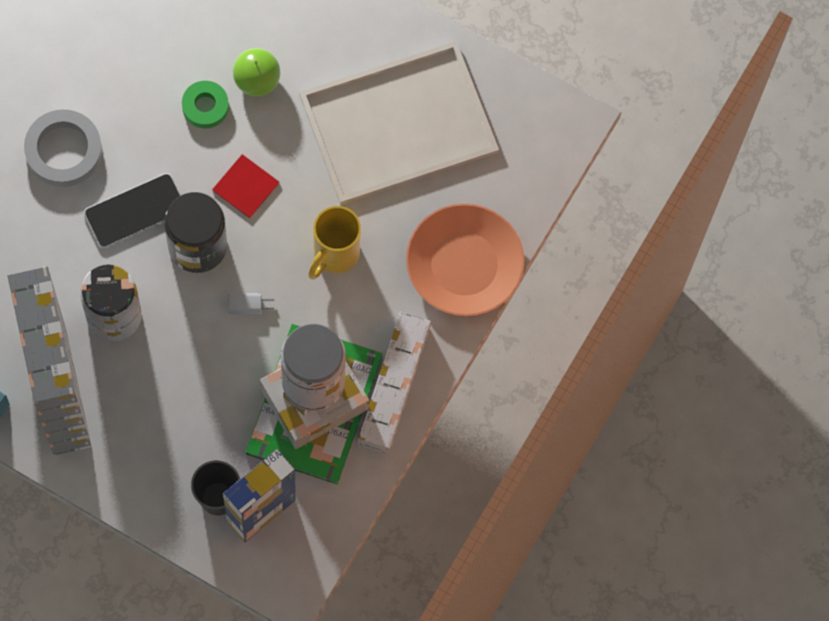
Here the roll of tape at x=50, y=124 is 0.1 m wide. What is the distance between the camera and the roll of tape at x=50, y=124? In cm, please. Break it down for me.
Physical size ≈ 10.0 cm (as stated)
Endpoints: (26, 160), (99, 136)
Size in the image = √((99 - 26)² + (160 - 136)²) = 77 px
Focal length ≈ 2840 px
Depth = focal length · physical size / size in the image = 2840 · 10.0 / 77 = 368.8 cm
